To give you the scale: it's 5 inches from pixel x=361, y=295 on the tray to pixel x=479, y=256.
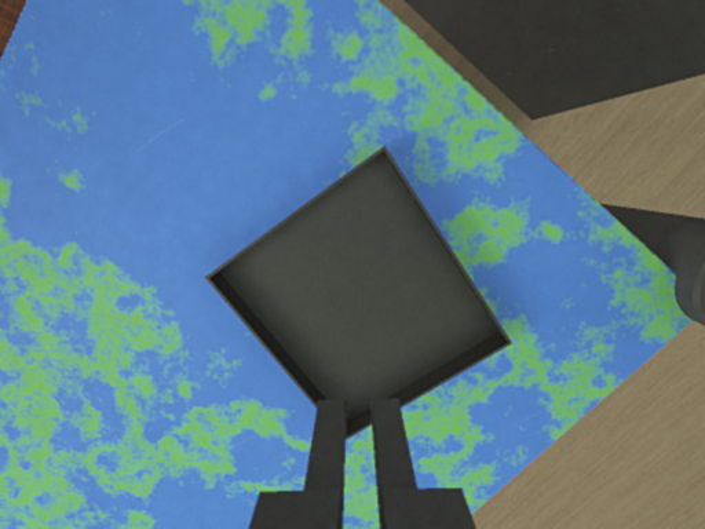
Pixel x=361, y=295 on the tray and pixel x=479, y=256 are 5 inches apart.
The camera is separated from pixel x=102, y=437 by 16 inches.
